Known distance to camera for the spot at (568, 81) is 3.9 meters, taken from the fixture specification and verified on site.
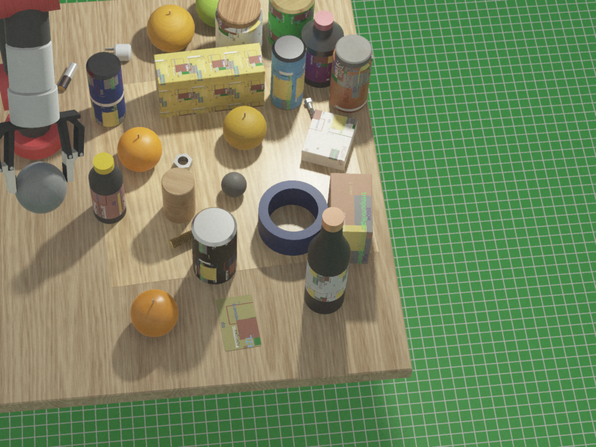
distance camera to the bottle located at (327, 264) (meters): 2.42
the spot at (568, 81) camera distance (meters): 3.9
